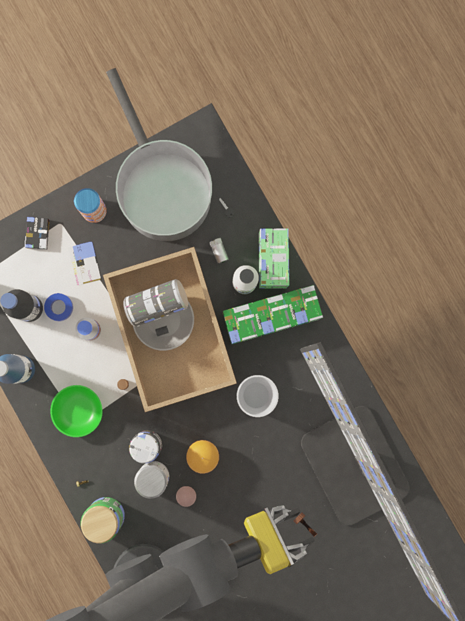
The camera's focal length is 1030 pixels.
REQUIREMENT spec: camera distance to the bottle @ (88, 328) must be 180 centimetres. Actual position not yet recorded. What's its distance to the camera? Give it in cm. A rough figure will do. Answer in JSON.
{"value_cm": 213}
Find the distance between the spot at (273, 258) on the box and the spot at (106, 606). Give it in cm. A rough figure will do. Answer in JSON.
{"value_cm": 79}
